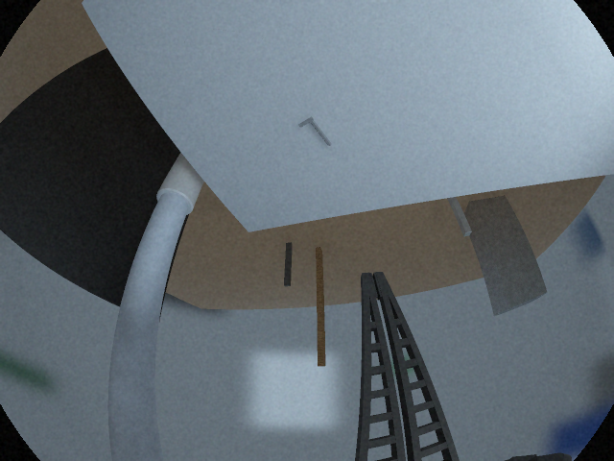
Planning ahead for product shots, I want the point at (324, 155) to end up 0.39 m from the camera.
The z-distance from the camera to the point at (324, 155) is 0.346 m.
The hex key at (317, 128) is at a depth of 0.298 m.
